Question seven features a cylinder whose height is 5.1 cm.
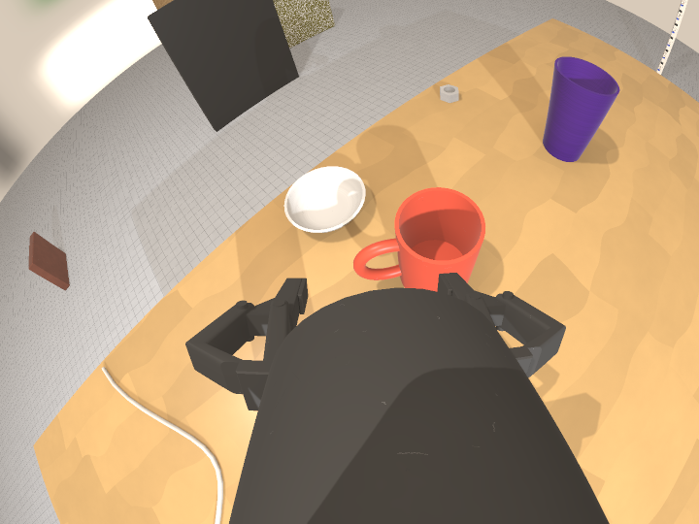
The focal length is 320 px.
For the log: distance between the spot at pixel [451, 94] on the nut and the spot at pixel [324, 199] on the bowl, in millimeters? 232
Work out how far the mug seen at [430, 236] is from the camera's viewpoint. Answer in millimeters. 293
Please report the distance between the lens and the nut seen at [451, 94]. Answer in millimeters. 380
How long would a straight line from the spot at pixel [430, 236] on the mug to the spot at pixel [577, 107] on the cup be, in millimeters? 211
